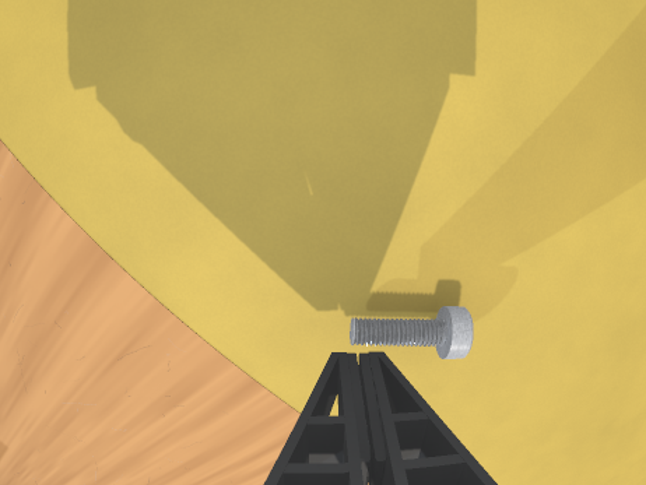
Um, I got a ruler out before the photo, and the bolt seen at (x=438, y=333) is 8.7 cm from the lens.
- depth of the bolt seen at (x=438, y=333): 8.7 cm
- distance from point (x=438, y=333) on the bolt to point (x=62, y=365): 11 cm
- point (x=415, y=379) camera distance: 10.3 cm
